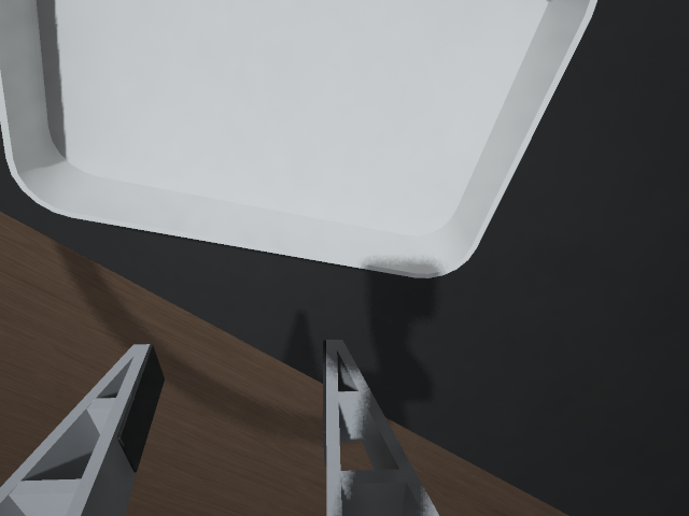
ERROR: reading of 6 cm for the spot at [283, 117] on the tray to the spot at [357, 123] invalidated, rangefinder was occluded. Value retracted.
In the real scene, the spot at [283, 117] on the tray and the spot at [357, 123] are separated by 4 cm, point to point.
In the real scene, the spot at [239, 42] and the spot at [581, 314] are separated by 32 cm, point to point.
